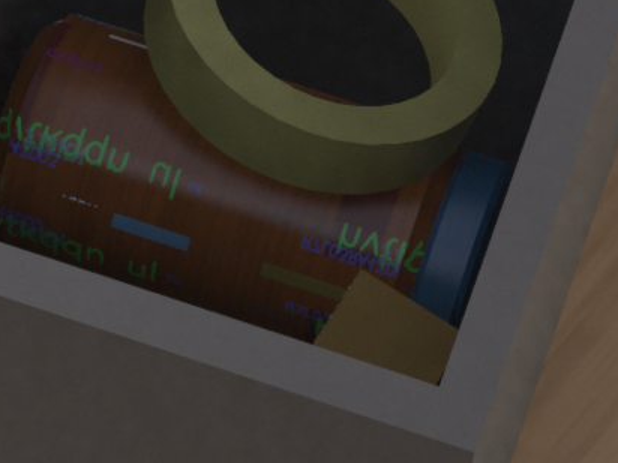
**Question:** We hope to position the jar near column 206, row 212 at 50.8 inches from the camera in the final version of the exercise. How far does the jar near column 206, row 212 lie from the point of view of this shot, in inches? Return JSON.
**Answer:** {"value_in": 47.4}

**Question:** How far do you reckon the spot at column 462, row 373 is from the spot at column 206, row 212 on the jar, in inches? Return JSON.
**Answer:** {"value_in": 7.5}

